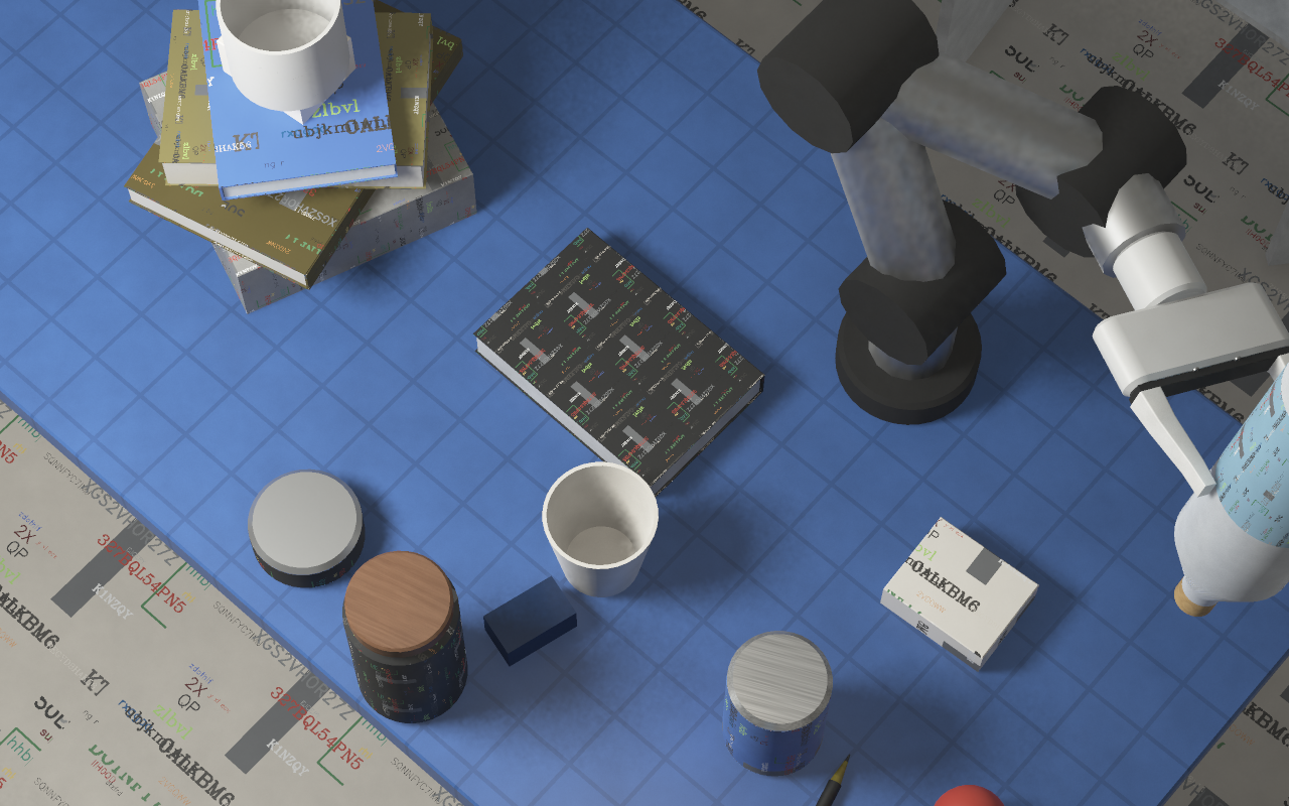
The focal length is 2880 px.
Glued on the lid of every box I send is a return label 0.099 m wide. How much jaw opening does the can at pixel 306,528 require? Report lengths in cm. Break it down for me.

Distance ≈ 212.6 cm
Edges: (249, 540), (362, 517)
Size in the image = √((362 − 249)² + (540 − 517)²) = 115 px
Real size = distance × size in the image ÷ focal length = 212.6 × 115 ÷ 2880 = 8.5 cm
